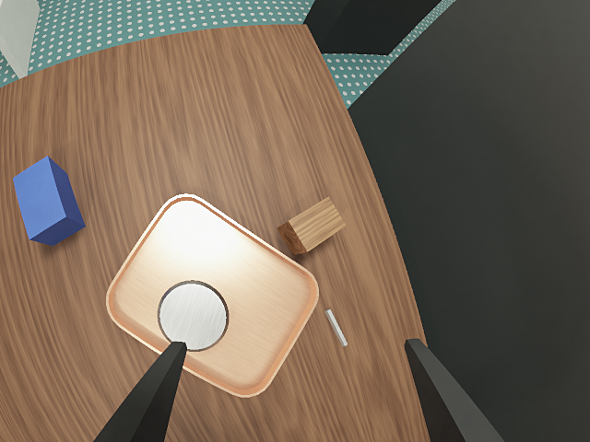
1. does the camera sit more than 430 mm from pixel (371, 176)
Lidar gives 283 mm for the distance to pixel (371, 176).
no
